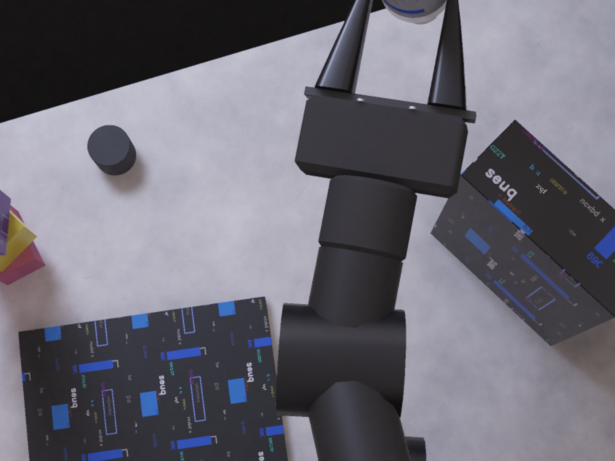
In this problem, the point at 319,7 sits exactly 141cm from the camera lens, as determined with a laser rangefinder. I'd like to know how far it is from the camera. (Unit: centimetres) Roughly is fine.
It's 141cm, as stated.
